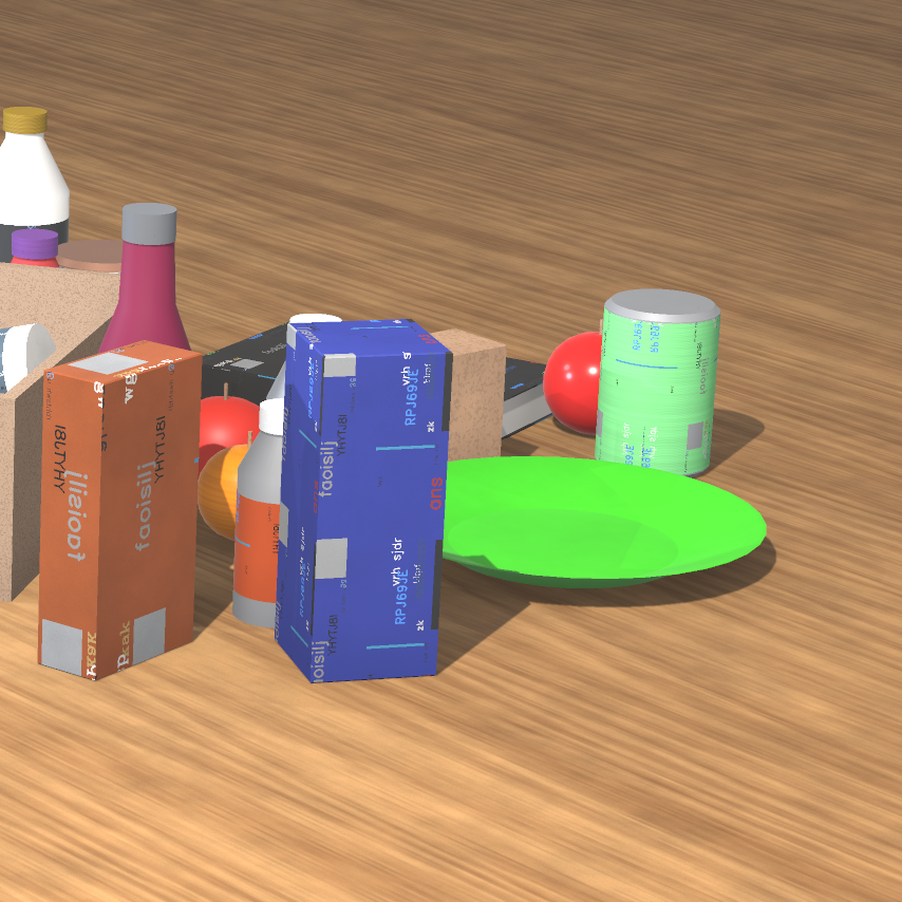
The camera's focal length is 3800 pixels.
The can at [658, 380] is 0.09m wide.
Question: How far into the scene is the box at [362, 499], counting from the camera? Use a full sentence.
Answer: Measured from the camera, the box at [362, 499] is 2.49m away.

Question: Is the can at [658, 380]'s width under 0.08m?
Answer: no

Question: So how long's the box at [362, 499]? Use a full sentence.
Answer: Along its longest axis, the box at [362, 499] measures 0.24m.

